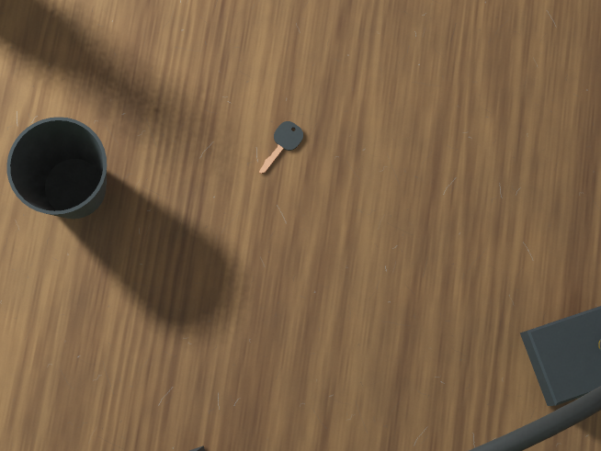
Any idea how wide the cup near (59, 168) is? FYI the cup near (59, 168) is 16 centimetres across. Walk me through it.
True size ≈ 16.0 cm (your figure)
Answer: 16.0 cm
